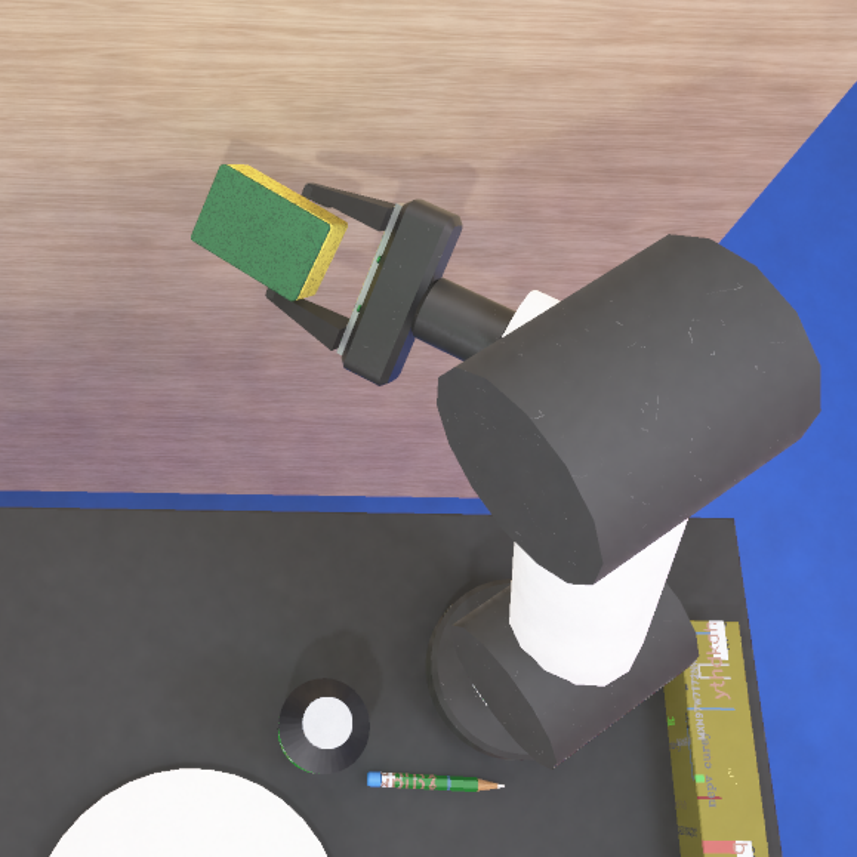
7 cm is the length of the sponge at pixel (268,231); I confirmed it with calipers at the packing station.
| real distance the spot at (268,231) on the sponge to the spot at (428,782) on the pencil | 31 cm. |
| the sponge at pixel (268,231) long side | 7 cm. |
